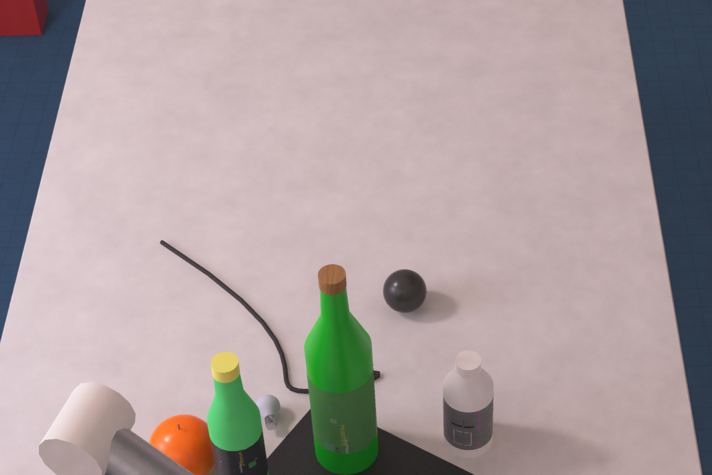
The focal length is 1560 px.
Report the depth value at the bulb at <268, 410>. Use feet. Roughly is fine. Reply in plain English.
Its depth is about 6 ft.
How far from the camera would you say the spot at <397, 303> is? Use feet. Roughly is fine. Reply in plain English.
I'd estimate 7 ft.
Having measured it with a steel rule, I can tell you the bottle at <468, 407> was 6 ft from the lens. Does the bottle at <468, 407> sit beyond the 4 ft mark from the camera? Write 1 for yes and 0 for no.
1
